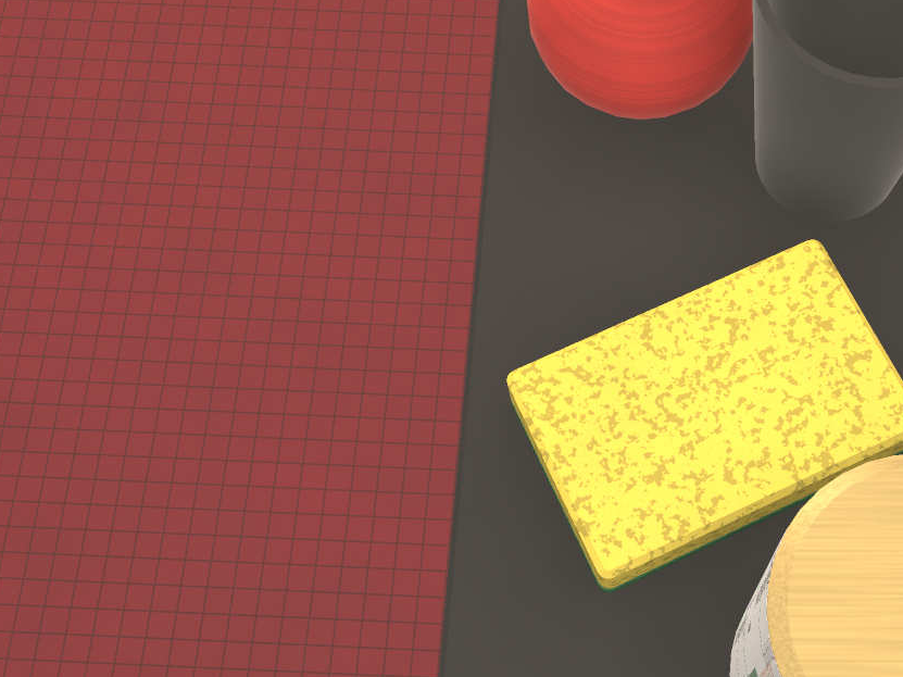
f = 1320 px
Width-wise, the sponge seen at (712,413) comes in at 72 mm.
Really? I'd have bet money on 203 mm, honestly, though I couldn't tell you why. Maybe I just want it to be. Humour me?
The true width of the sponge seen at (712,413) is 72 mm.
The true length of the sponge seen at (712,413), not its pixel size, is 109 mm.
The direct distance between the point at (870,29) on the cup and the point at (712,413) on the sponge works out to 136 mm.
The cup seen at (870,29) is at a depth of 425 mm.
